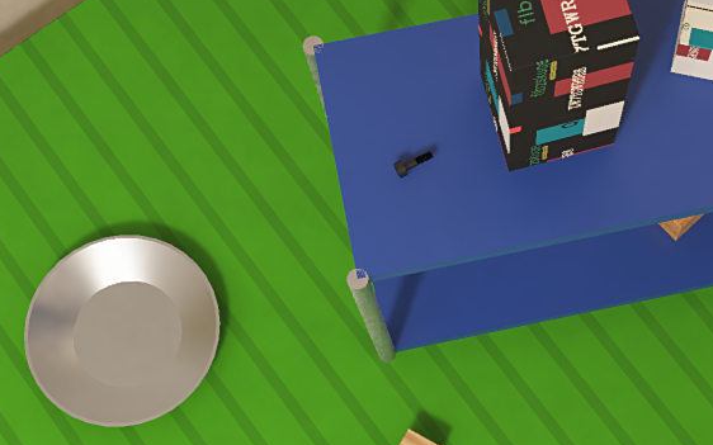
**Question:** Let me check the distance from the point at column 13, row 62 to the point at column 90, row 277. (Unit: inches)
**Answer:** Close to 8.7 inches.

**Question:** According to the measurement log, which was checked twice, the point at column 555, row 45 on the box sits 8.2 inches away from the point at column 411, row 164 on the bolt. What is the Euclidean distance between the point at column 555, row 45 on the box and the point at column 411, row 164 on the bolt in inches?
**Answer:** It comes to 8.2 inches.

